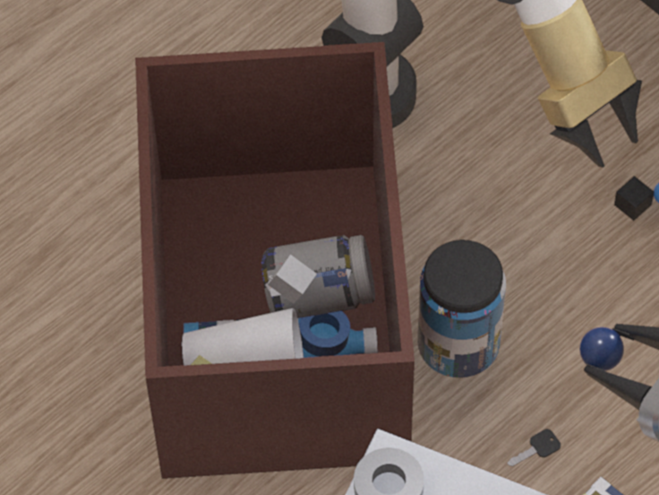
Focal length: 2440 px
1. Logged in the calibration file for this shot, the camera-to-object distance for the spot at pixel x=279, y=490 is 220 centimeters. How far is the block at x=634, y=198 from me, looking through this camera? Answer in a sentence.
The depth is 233 centimeters.
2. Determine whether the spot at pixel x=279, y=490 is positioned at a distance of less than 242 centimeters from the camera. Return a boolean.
True
